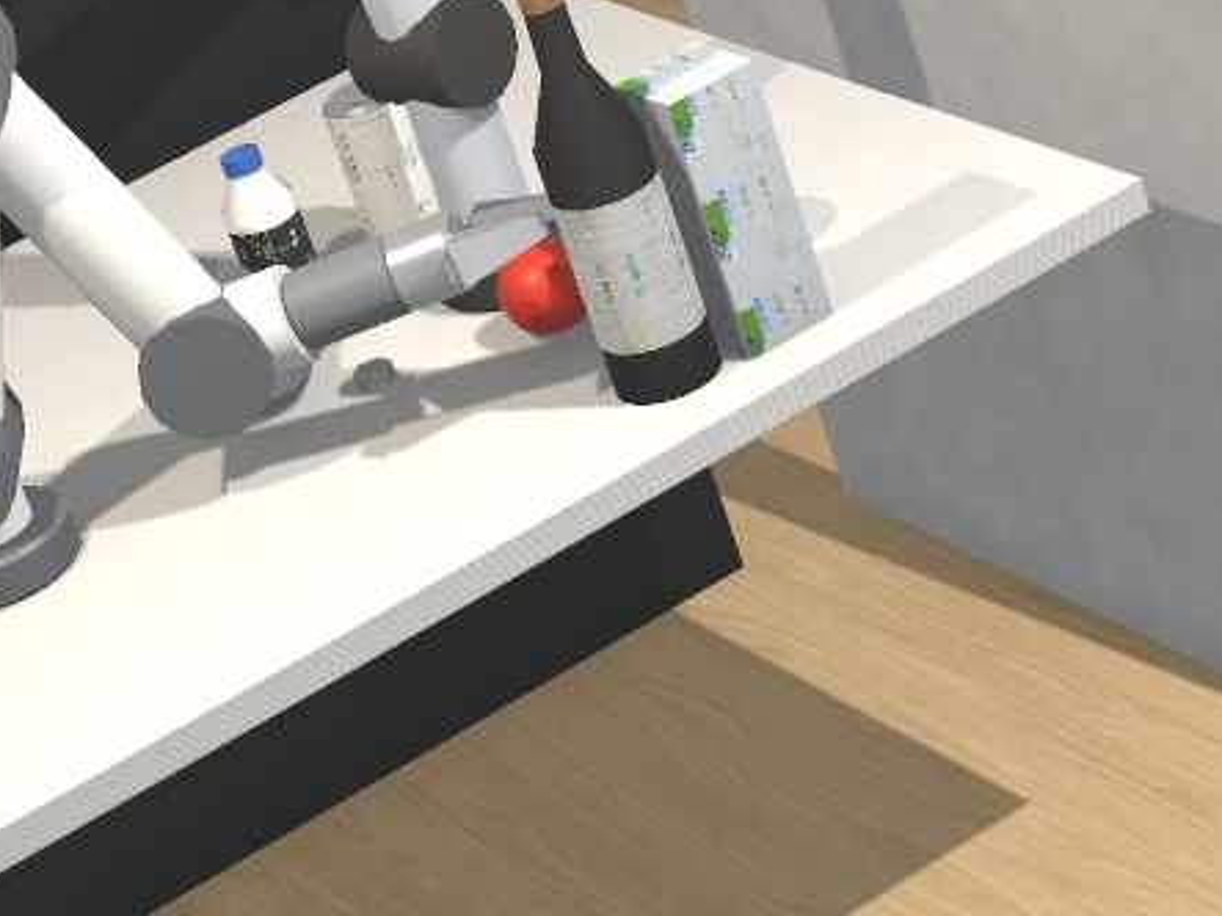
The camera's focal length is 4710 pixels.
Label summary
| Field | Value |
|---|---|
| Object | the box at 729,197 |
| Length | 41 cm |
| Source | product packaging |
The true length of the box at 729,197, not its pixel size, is 41 cm.
